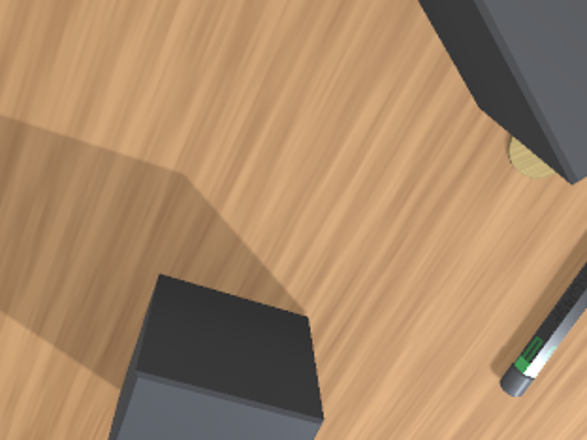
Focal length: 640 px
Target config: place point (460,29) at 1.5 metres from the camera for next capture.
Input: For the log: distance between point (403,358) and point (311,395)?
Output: about 0.063 metres
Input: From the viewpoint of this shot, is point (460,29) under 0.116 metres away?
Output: no
